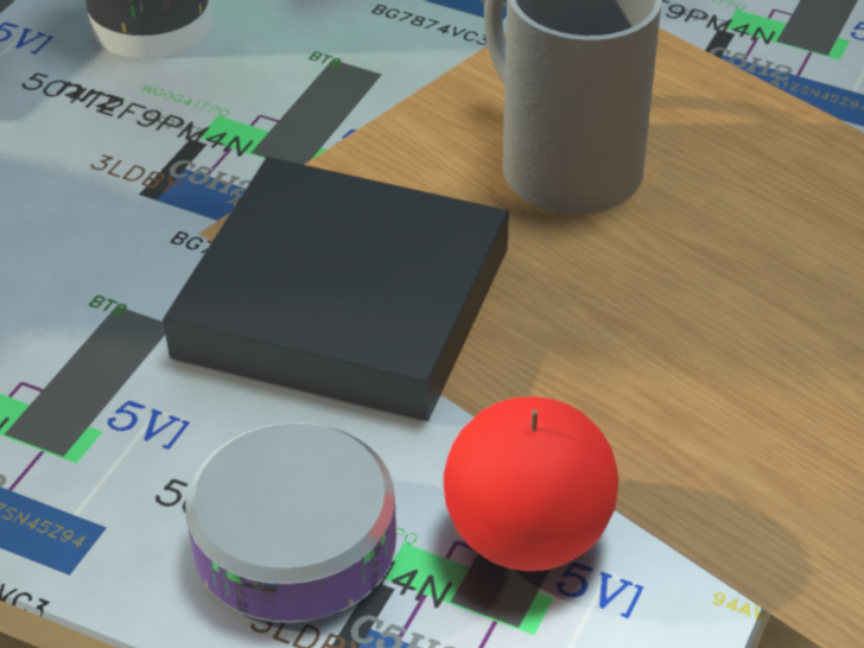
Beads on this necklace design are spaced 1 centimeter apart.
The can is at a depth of 68 centimeters.
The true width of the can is 8 centimeters.
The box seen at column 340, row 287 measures 13 centimeters across.
